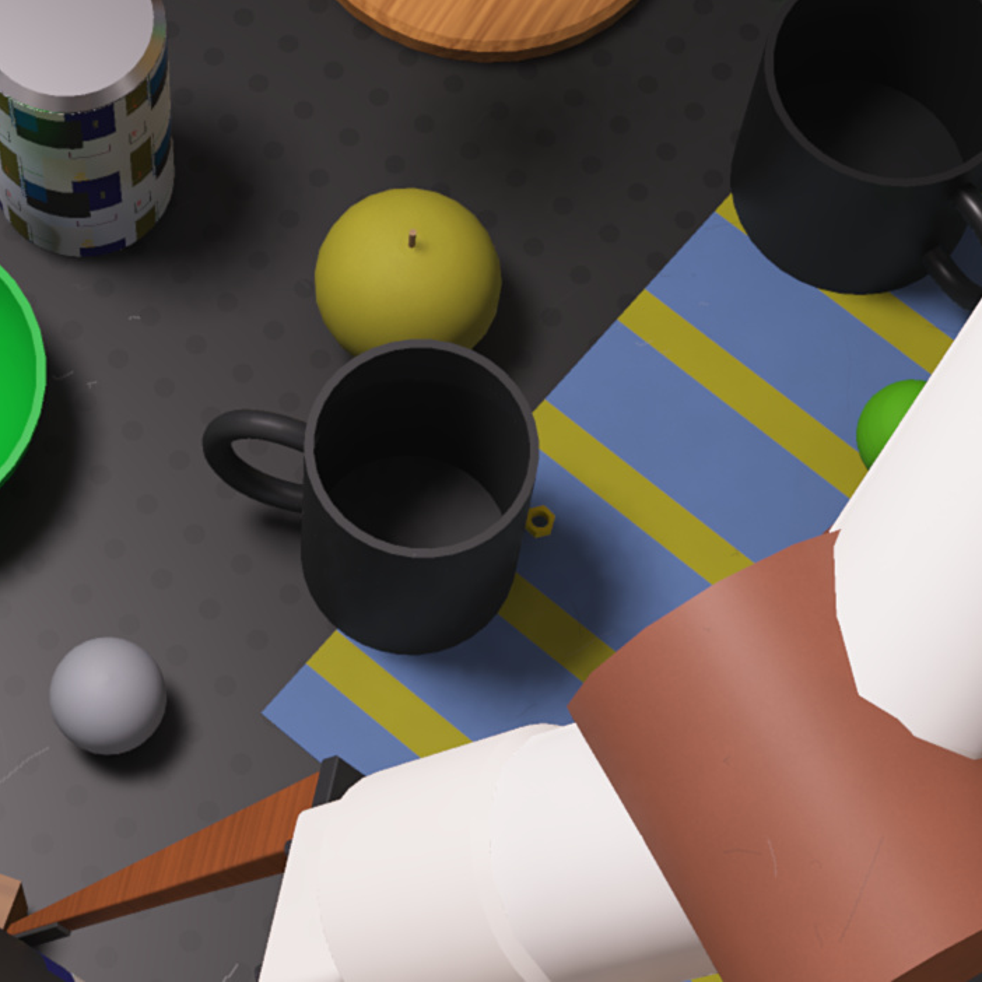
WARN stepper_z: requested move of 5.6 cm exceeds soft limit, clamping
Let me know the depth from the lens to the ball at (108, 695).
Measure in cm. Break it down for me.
Physical span: about 3.9 cm
Edge pixels: (66, 736), (148, 654)
Span in pixels = sqrt((148 - 66)^2 + (736 - 654)^2) = 116 px
Focal length: about 3300 px
Depth = focal length * physical span / span in pixels = 3300 * 3.9 / 116 = 110.9 cm
